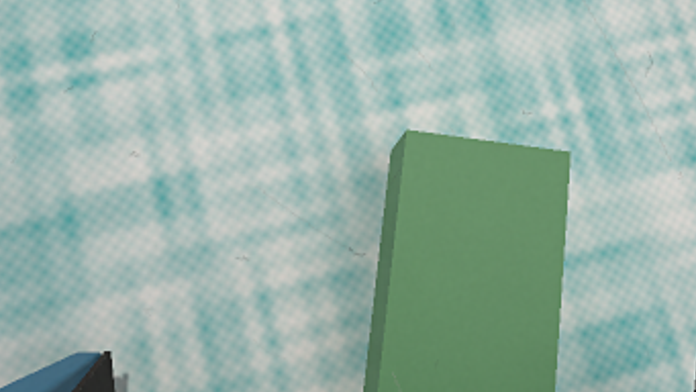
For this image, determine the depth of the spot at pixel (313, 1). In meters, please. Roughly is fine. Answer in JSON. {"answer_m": 0.12}
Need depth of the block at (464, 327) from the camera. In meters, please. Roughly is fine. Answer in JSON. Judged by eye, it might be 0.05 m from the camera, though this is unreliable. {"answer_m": 0.1}
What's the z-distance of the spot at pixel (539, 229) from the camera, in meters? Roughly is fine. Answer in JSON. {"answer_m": 0.1}
